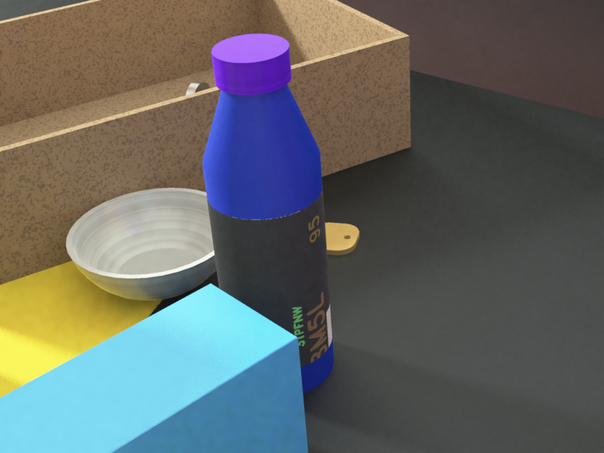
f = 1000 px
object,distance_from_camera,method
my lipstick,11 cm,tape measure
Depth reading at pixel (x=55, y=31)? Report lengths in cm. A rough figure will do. 69 cm
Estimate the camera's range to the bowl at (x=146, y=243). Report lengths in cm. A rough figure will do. 55 cm
